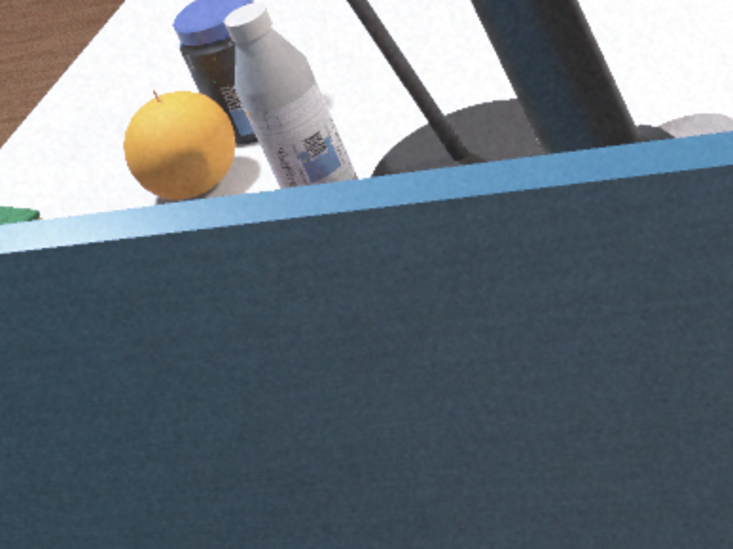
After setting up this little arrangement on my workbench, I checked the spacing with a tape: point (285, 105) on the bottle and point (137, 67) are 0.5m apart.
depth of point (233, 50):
2.2m
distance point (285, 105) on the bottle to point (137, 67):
0.5m
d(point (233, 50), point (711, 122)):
0.5m
